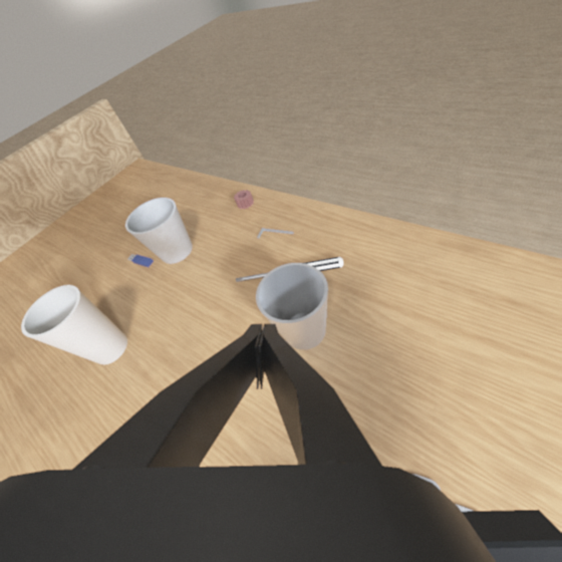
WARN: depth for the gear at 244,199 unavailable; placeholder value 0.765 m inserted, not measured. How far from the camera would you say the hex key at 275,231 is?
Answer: 0.463 m
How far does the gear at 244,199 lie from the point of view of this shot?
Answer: 0.506 m
